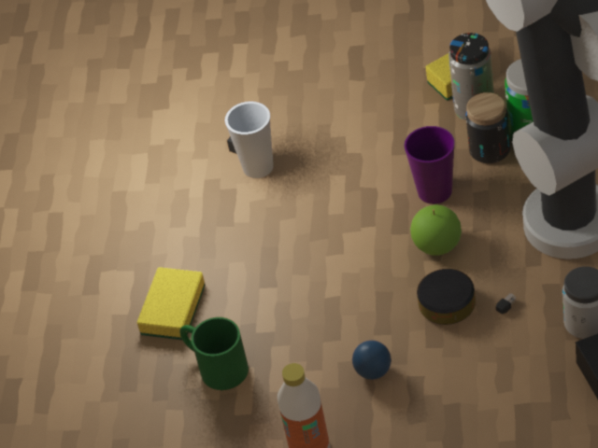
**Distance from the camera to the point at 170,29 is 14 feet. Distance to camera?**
14 feet

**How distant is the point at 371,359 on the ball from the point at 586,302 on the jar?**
1.3 feet

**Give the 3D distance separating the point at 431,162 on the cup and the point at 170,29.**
2.7 feet

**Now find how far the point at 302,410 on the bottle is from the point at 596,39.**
2.6 feet

